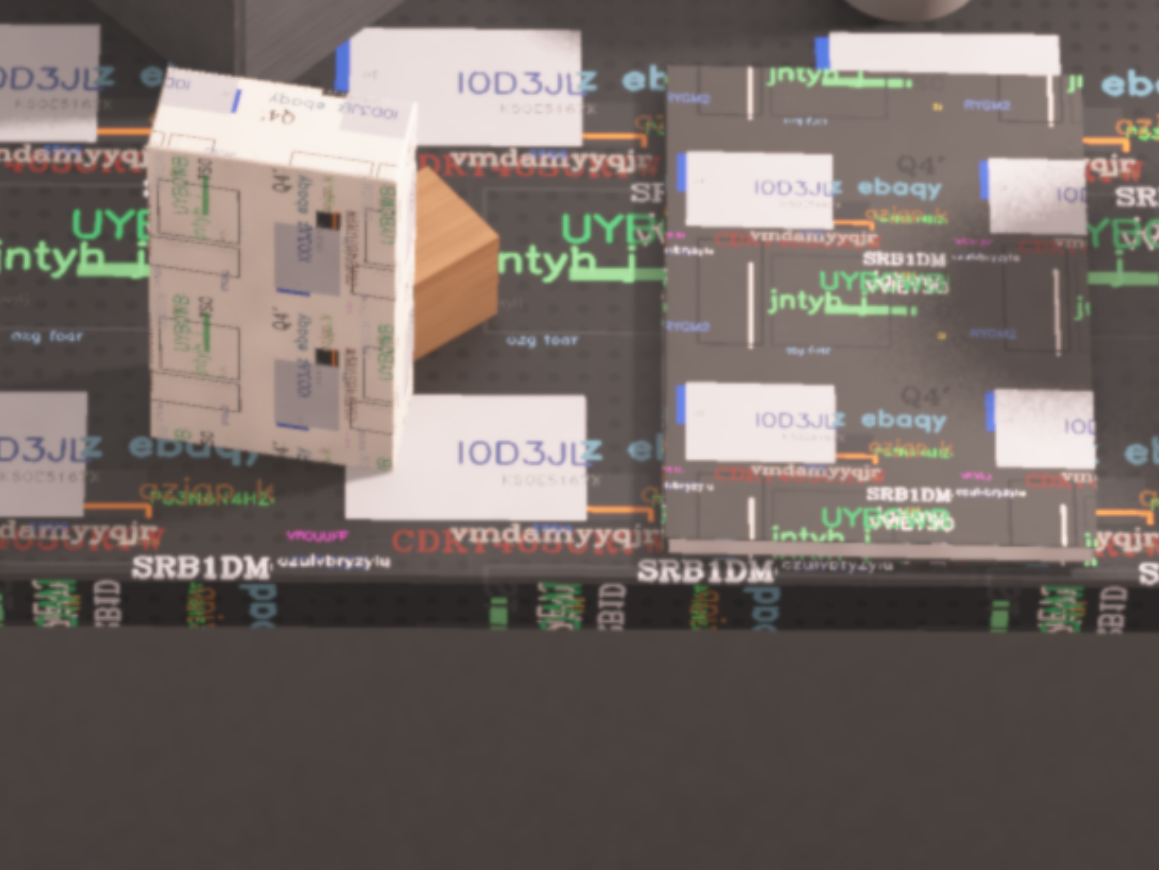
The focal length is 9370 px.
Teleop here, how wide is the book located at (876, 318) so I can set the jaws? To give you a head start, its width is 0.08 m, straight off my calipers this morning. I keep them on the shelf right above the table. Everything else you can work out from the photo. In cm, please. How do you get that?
Real size = 8.0 cm (given)
There's nothing to calculate: the width is 8.0 cm.
